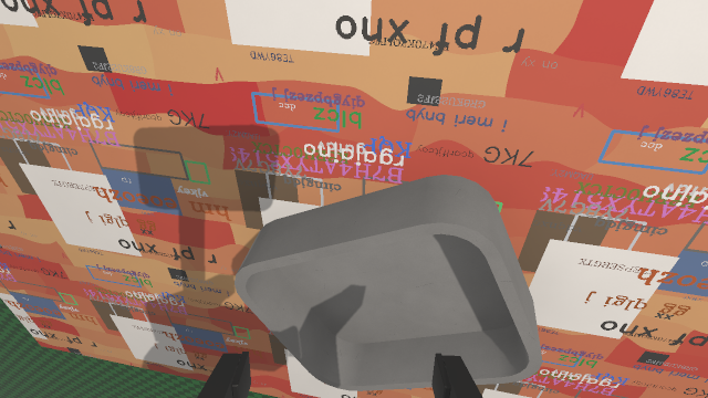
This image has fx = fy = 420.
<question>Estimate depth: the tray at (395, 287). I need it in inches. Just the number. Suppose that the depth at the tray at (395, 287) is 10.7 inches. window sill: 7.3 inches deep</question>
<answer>10.7</answer>
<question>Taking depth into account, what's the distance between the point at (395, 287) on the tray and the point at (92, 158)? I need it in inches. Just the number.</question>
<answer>8.1</answer>
